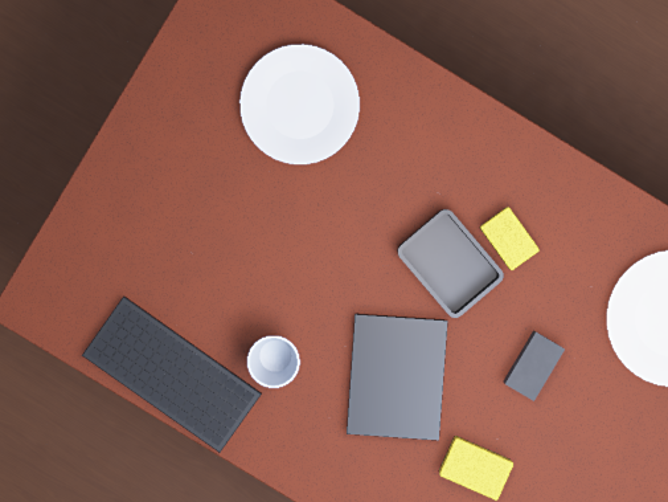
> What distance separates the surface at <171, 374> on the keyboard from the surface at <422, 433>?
0.46m
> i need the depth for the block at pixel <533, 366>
2.98m
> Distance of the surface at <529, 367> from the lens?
2.98m
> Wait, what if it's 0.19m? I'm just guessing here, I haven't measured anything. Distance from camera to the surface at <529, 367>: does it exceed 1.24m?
Yes
